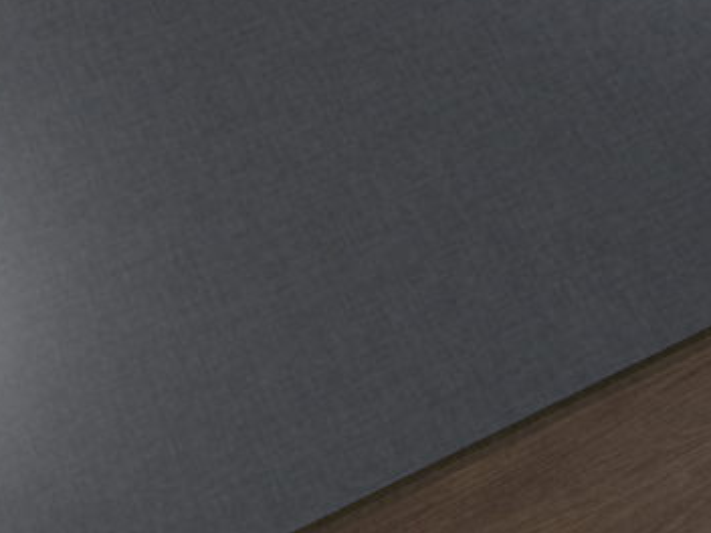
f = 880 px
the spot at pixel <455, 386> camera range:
230 mm
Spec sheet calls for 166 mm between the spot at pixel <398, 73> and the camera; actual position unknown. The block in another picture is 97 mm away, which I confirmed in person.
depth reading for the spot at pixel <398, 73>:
263 mm
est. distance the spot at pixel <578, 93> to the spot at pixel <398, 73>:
53 mm
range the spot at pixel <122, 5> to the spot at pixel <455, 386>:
155 mm
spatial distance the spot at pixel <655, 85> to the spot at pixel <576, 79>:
23 mm
